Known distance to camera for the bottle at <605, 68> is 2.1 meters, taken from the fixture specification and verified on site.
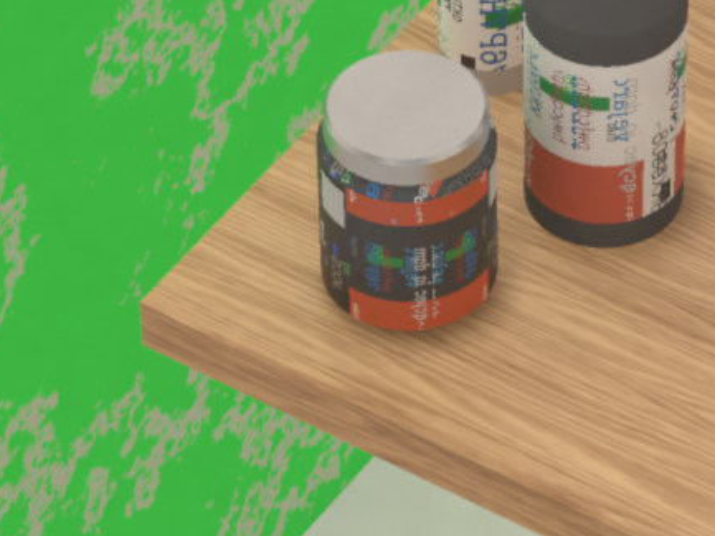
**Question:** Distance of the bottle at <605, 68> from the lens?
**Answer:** 2.1 meters

